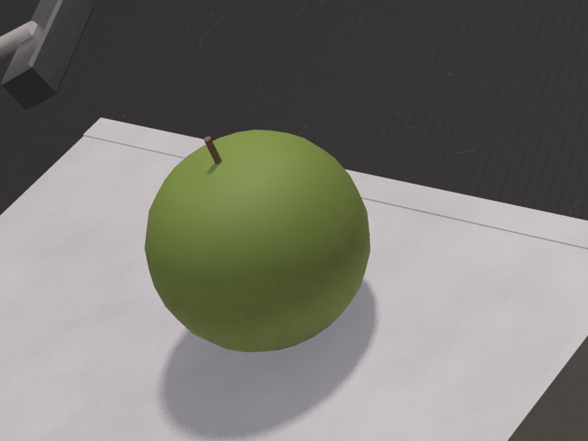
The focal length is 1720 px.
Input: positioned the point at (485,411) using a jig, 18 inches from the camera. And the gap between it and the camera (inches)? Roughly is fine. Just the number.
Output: 18
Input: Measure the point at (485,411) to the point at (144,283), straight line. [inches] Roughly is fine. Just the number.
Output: 6
